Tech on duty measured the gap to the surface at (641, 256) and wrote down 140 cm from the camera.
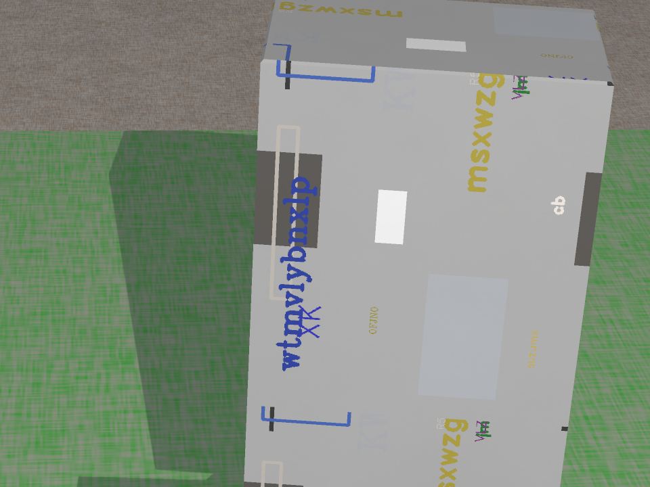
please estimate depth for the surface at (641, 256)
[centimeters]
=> Using the given value, 140 cm.
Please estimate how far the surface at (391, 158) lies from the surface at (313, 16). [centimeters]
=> 6 cm
